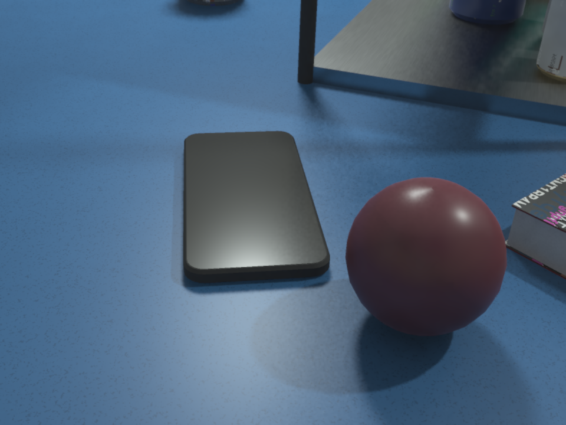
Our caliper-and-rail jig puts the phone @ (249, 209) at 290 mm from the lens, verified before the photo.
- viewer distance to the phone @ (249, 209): 290 mm
